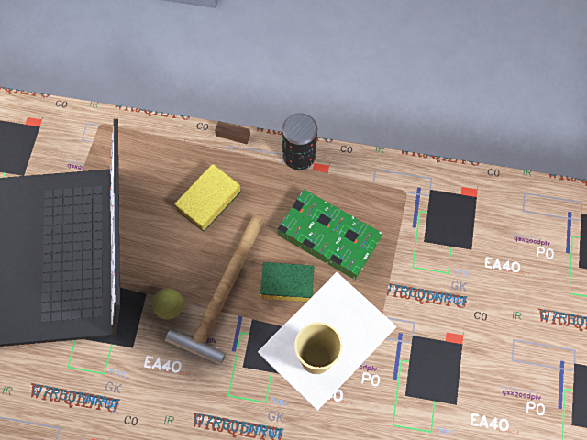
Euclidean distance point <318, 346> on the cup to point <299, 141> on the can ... 0.44 m
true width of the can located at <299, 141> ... 0.06 m
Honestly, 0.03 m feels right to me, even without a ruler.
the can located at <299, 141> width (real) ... 0.06 m
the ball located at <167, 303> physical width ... 0.05 m
